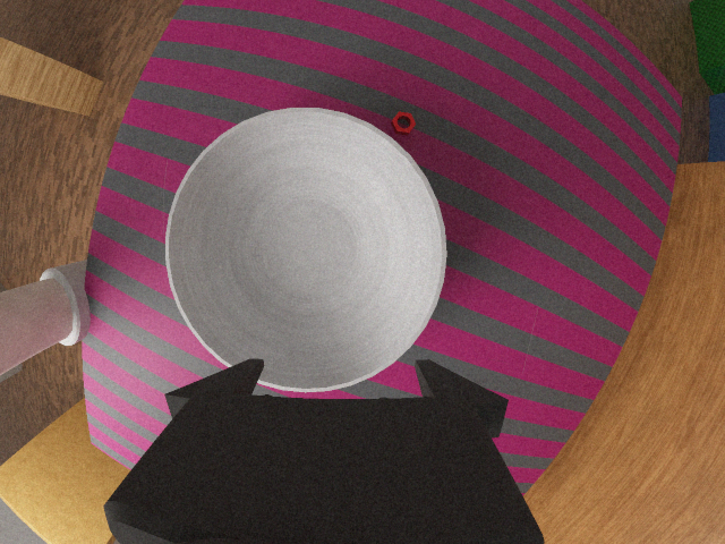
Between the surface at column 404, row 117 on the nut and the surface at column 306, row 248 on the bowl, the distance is 12.7 centimetres.
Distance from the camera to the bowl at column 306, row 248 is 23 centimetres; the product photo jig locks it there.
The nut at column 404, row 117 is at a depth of 21.3 centimetres.
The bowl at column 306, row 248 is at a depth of 23 centimetres.
